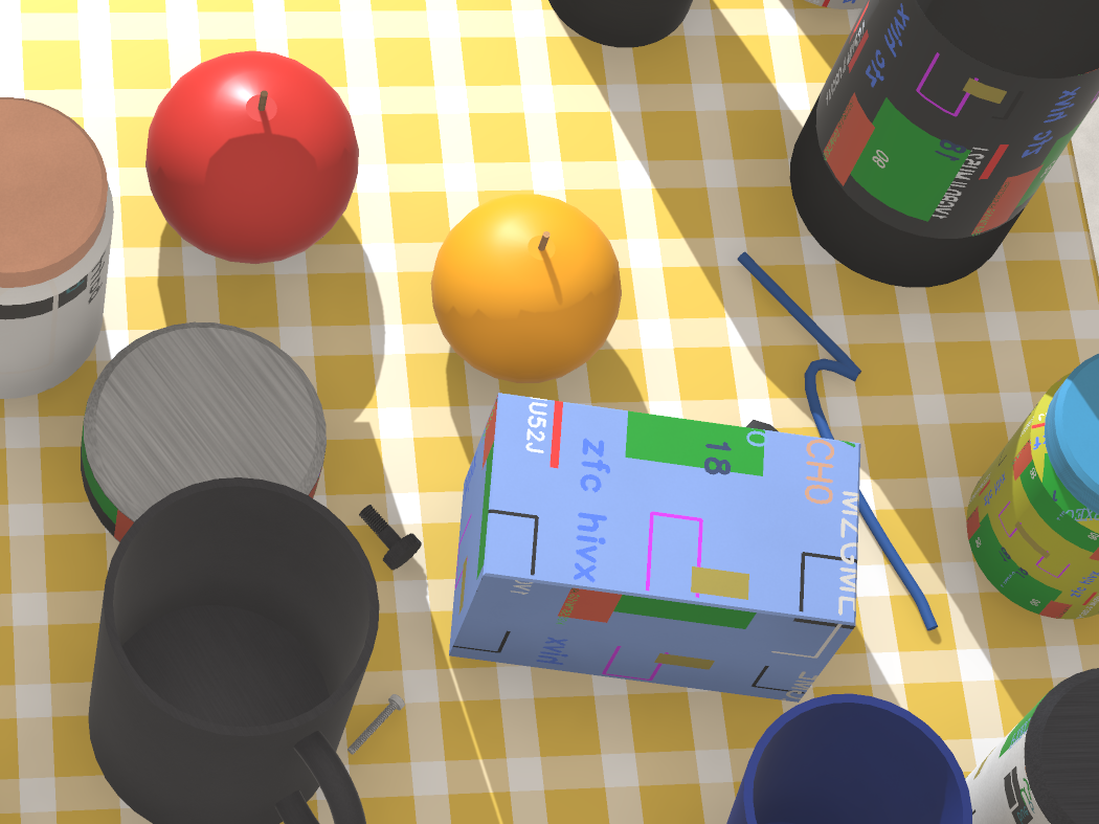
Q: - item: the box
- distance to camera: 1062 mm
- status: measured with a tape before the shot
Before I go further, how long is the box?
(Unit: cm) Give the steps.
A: Distance from the camera ≈ 106.2 cm (your figure)
Edges: (460, 522), (856, 575)
Apparent span = √((856 - 460)² + (575 - 522)²) = 400 px
Focal length ≈ 3110 px
Actual span = distance from the camera · apparent span / focal length = 106.2 · 400 / 3110 = 13.7 cm
